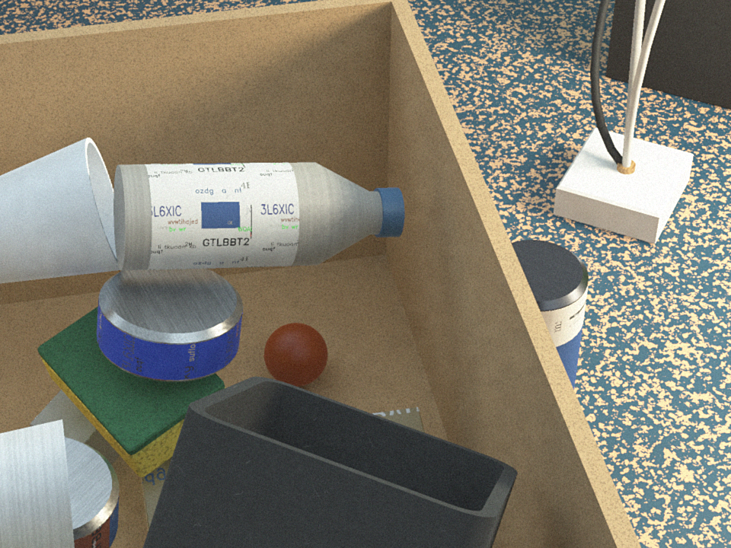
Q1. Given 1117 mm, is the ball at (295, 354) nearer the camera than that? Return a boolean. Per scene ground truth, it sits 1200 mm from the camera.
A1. False

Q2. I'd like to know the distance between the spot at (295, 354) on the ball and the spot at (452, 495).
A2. It comes to 295 mm.

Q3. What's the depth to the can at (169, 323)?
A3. The depth is 1044 mm.

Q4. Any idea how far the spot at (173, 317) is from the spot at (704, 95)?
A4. I get 659 mm.

